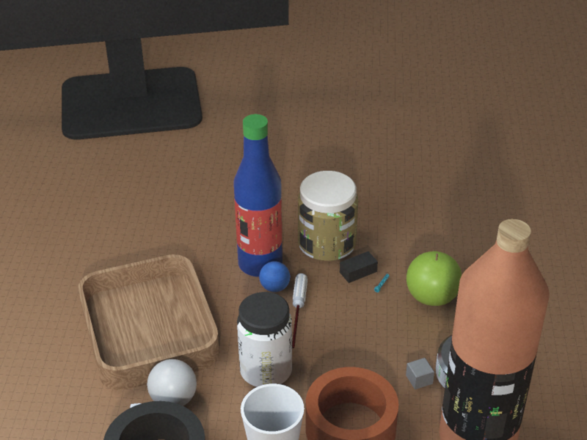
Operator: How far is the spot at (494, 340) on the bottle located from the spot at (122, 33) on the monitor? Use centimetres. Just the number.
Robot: 83.9
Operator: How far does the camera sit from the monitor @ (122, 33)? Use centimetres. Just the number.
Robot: 158.8
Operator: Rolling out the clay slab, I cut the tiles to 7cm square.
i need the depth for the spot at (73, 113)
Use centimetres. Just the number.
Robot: 164.4
